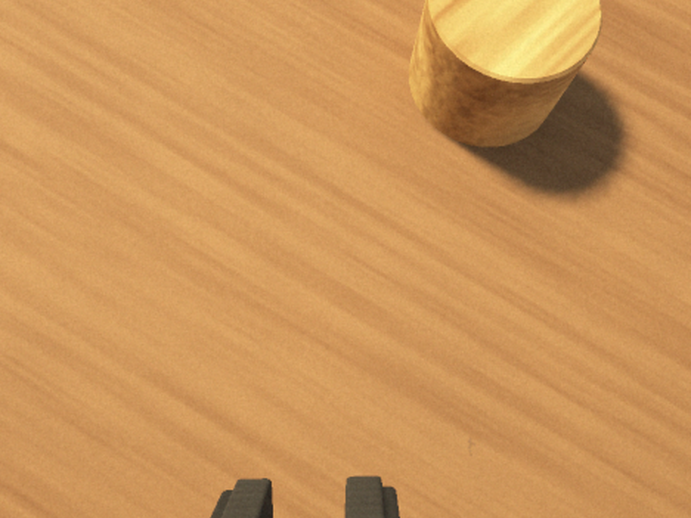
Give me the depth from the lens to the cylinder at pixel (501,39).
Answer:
Roughly 0.139 metres.
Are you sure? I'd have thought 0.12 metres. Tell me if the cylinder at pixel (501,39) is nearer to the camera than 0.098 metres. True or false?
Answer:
False.
